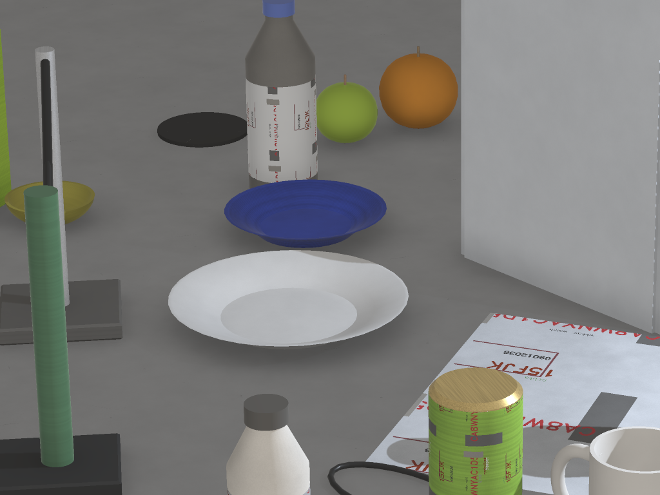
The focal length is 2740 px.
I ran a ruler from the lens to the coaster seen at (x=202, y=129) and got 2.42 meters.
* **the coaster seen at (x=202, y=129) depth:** 2.42 meters
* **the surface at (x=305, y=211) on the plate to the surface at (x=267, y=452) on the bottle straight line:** 0.65 meters
